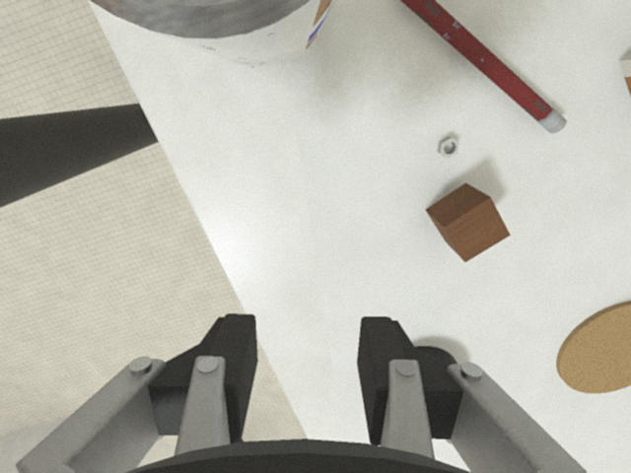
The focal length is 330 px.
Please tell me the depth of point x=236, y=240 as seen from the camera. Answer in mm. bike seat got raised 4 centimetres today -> Approx. 205 mm.
